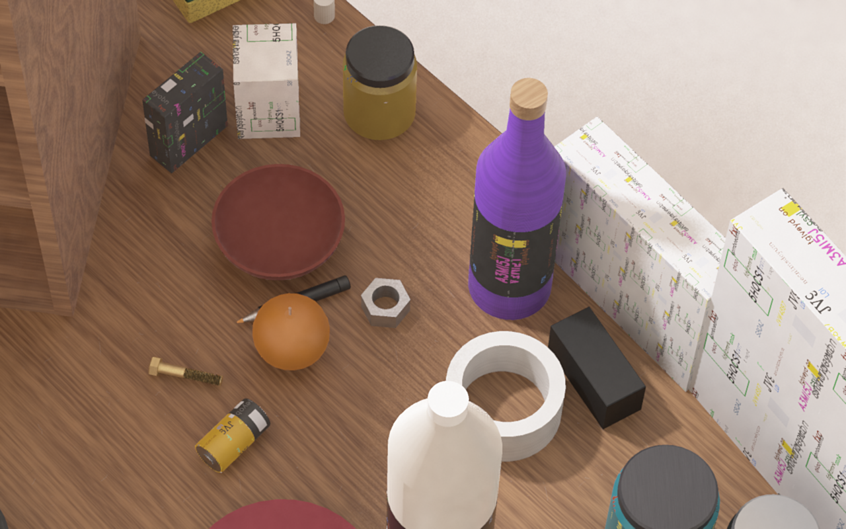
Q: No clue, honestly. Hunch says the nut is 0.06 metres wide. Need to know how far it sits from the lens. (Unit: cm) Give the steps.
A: Physical size ~ 4.4 cm
Opposite edges: (361, 301), (410, 305)
Size in pixels = sqrt((410 - 361)**2 + (305 - 301)**2) = 49 px
Focal length ~ 2420 px
Depth = focal length * physical size / size in pixels = 2420 * 4.4 / 49 = 217.3 cm
